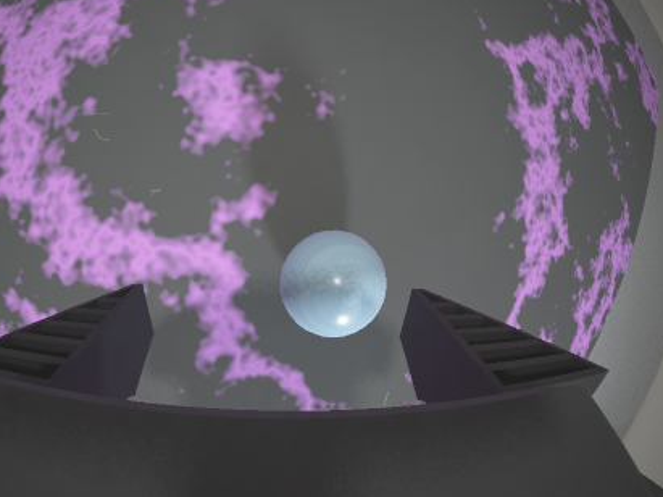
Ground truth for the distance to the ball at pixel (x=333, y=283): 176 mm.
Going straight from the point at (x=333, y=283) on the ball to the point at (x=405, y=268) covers 101 mm.
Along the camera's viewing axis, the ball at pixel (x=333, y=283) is 176 mm out.
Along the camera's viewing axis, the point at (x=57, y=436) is 25 mm out.
